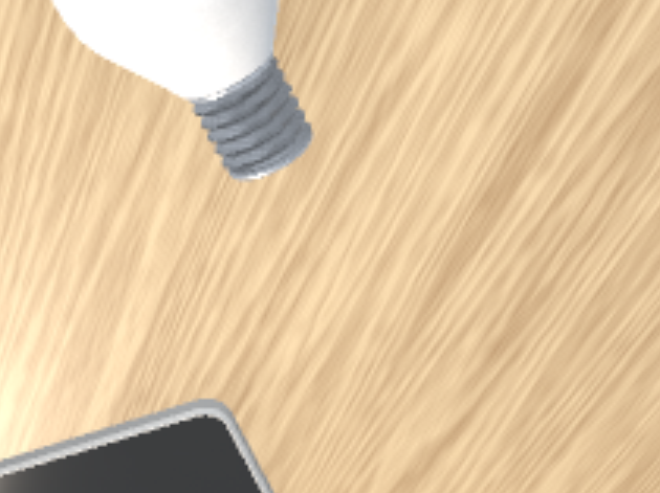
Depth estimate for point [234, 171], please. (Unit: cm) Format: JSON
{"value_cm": 21.7}

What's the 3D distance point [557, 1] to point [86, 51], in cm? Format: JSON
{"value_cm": 13.3}

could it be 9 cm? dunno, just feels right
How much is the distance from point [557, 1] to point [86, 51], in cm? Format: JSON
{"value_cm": 13.3}

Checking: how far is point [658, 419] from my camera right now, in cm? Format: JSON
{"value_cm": 32.1}

